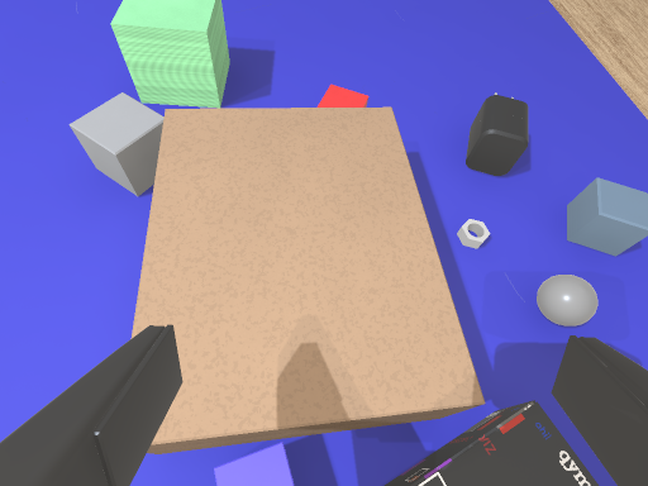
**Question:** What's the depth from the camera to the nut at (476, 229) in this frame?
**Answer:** Estimated at 9.6 inches.

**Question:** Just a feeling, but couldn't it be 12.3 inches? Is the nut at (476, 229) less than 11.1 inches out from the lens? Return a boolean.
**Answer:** true

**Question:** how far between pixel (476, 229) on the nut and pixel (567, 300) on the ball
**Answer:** Roughly 2.7 inches.

